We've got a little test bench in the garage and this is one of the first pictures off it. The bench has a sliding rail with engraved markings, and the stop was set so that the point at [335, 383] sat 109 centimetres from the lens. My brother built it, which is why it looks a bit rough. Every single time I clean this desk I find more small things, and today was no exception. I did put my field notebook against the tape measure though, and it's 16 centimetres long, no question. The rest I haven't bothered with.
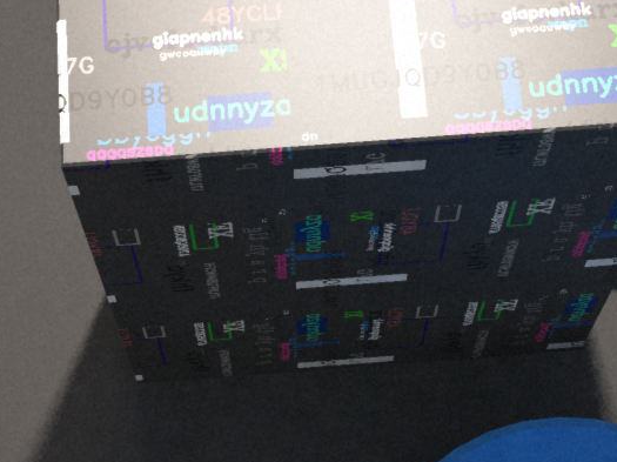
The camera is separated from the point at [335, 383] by 109 centimetres.
